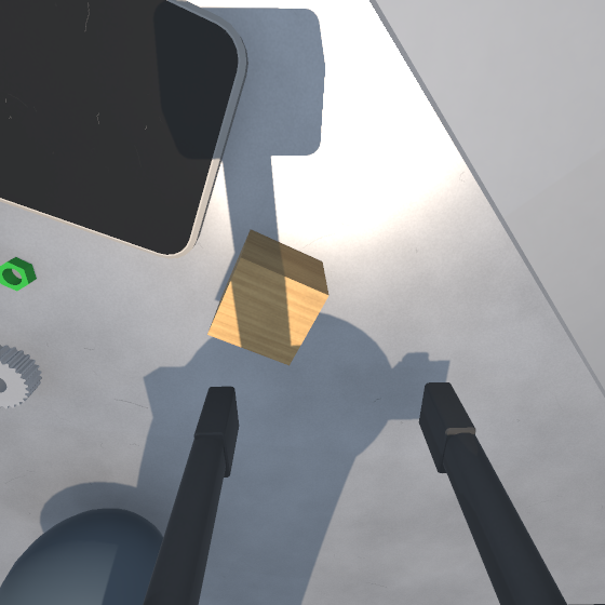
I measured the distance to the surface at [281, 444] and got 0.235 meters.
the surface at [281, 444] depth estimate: 0.235 meters
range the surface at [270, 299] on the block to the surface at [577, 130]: 1.365 meters
